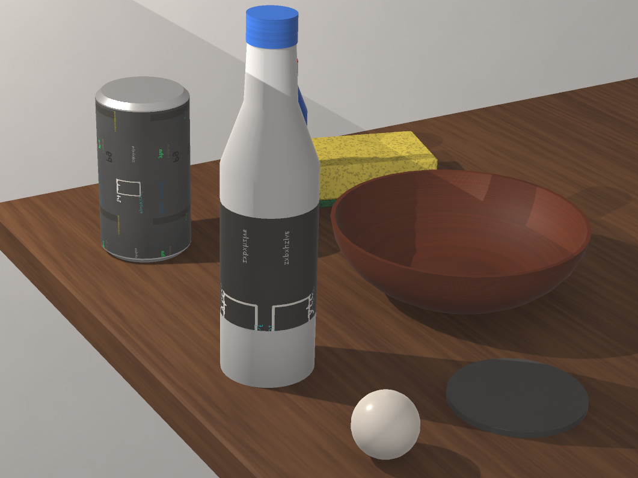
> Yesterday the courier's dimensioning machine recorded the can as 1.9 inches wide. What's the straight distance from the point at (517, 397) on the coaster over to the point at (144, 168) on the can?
9.2 inches
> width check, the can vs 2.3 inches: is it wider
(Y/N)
N
